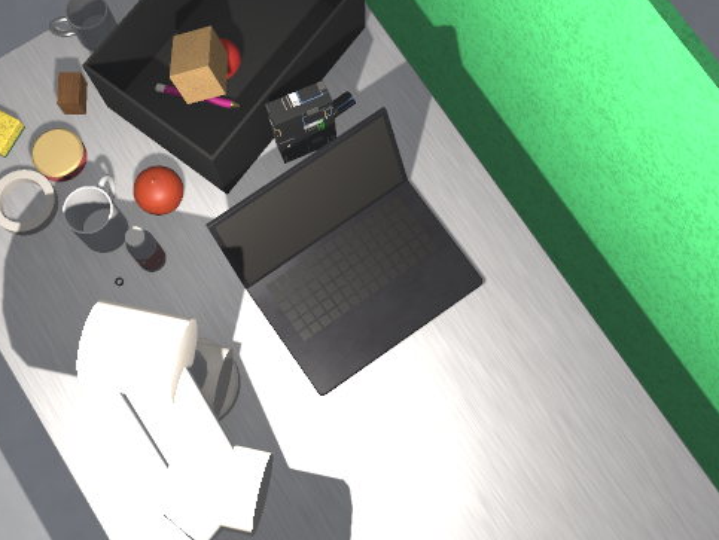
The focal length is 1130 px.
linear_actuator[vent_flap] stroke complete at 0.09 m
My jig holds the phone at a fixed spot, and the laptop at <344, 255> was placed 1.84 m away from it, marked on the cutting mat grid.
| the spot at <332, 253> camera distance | 1.84 m |
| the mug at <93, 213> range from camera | 1.87 m |
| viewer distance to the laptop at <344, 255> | 1.84 m |
